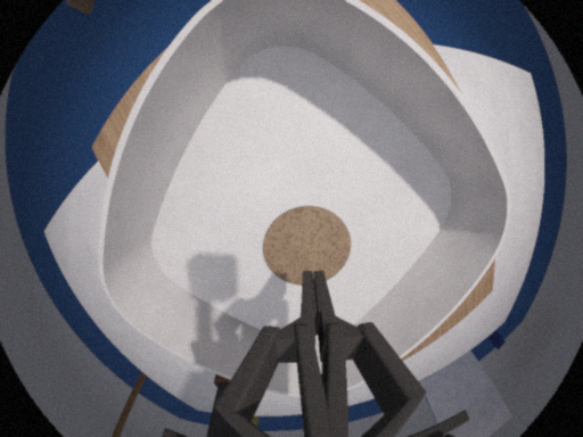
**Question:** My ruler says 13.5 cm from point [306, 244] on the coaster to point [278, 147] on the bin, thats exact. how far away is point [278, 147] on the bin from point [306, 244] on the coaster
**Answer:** 13.5 cm.

